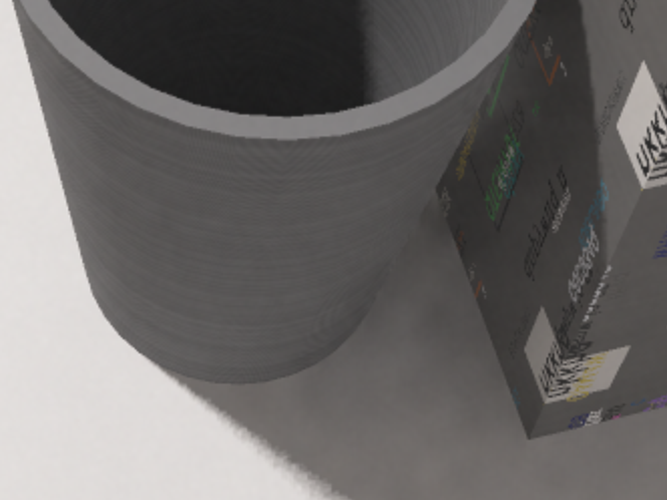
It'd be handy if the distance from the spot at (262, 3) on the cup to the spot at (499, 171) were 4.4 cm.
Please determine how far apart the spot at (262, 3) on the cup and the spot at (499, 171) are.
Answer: Around 4.5 cm.
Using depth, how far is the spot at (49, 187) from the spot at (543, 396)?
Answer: Around 8.7 cm.
